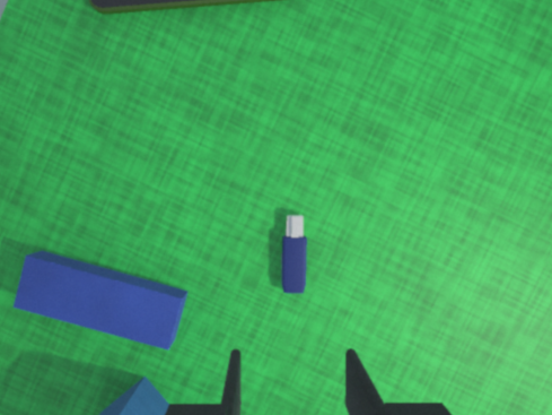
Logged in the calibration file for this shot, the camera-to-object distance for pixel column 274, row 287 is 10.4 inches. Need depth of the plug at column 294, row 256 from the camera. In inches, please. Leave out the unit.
10
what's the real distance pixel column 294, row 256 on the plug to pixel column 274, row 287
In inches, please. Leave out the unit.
1
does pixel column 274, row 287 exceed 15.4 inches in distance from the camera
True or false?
False
